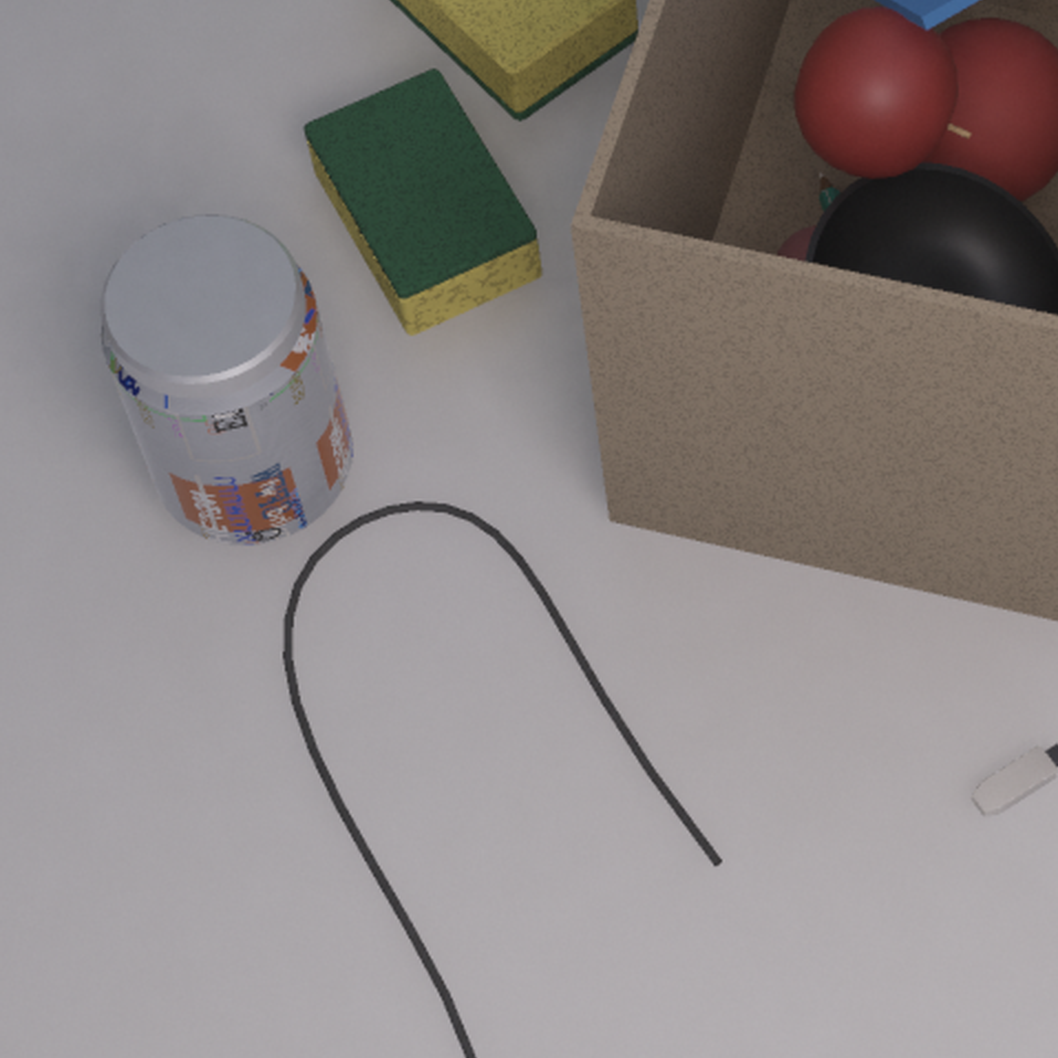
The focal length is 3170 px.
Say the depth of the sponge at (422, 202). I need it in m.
About 1.33 metres from the camera.
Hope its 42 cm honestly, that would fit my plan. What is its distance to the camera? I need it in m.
1.33 metres, roughly.
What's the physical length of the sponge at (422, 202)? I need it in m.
around 0.11 metres
